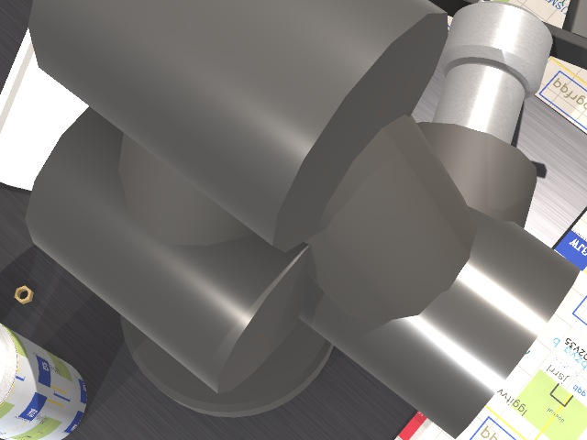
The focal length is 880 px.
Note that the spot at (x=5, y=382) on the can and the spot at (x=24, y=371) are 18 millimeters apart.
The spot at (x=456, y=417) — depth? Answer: 453 millimeters
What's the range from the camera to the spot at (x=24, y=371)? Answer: 505 millimeters
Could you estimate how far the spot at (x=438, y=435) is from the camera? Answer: 1325 millimeters
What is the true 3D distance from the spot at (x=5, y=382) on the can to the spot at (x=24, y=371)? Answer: 18 millimeters
